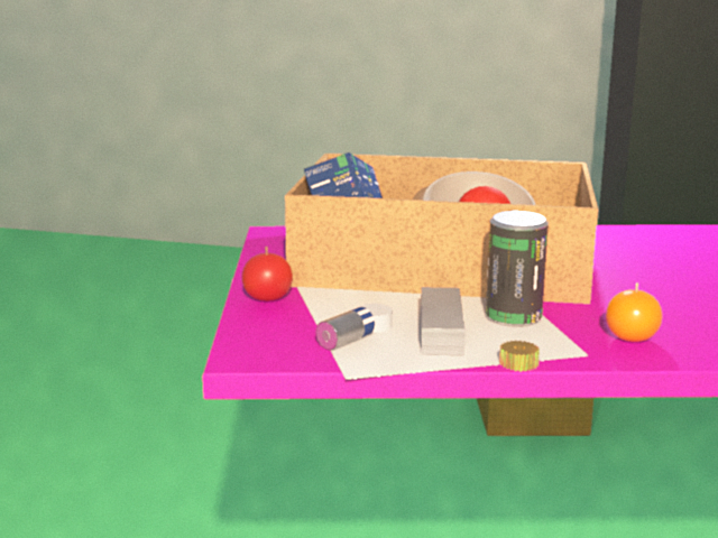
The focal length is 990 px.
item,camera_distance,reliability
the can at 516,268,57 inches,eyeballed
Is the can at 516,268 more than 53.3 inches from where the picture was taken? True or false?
false
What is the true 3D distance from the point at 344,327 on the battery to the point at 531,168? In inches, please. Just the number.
19.4
